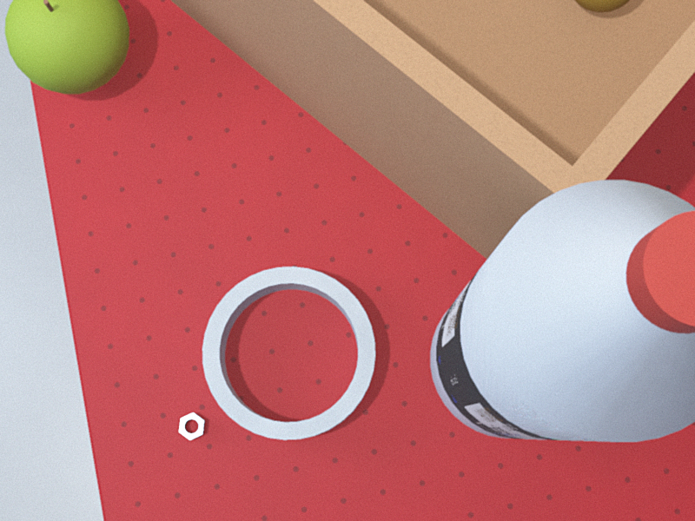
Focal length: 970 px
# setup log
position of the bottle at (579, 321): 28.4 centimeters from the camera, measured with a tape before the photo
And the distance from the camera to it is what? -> It's 28.4 centimeters.
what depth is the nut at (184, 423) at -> It's 54 centimeters away.
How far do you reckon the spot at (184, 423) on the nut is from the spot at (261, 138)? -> 17.2 centimeters
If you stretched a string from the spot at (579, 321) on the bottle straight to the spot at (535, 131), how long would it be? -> I get 30.6 centimeters.
